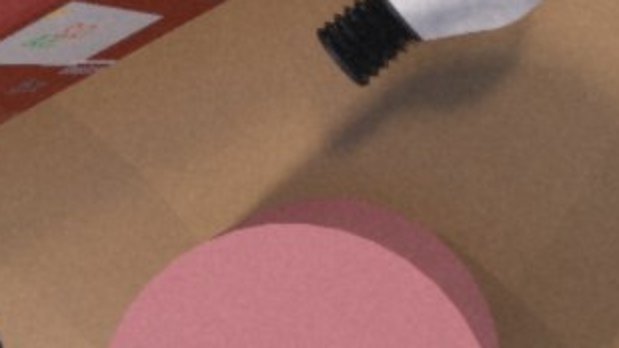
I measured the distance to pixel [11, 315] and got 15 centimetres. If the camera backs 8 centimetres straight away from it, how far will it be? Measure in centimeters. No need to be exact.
23 centimetres
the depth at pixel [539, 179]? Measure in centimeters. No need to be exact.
roughly 12 centimetres
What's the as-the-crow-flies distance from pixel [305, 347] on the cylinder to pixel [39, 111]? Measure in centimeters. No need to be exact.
roughly 7 centimetres
